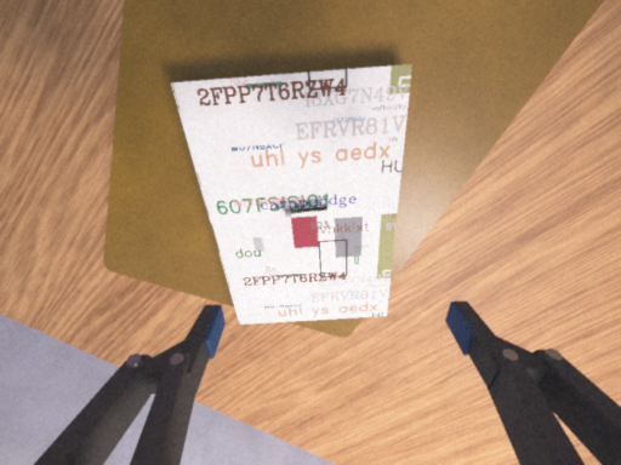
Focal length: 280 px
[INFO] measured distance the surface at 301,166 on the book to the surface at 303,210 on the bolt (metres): 0.03
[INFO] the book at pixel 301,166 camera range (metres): 0.19
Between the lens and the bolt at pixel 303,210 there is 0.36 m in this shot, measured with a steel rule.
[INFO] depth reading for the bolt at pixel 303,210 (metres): 0.36
